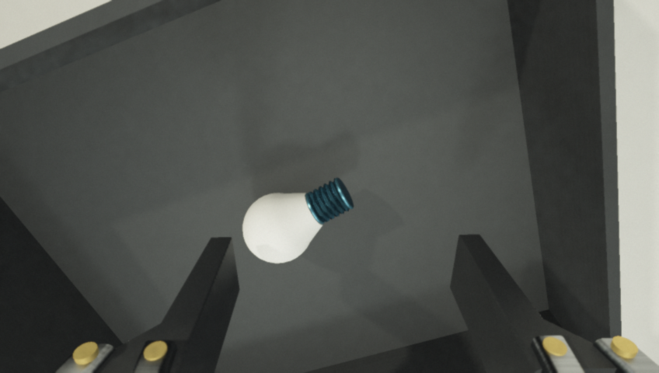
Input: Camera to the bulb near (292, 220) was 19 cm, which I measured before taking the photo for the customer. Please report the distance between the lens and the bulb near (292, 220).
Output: 19 cm
